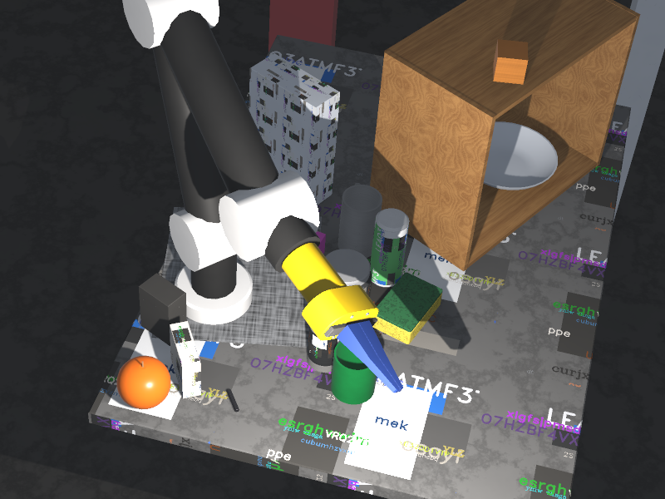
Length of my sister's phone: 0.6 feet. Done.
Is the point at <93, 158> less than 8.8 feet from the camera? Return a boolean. false
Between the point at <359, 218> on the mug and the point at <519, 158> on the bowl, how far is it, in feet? 1.3 feet
